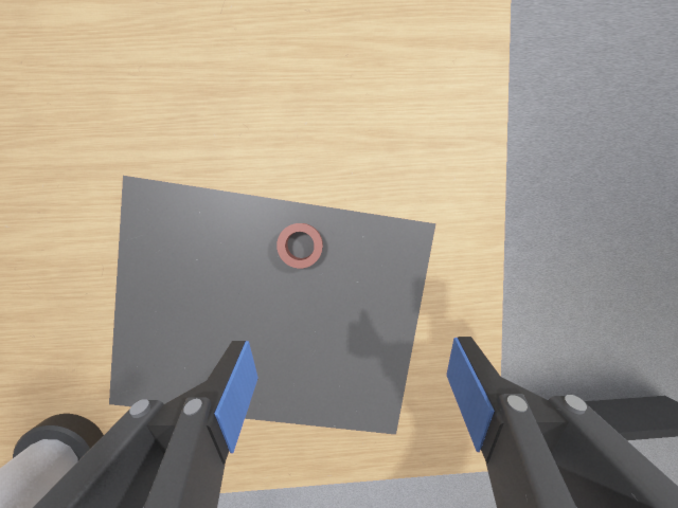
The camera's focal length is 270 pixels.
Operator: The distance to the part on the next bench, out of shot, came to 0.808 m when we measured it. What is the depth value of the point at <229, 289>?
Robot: 0.321 m
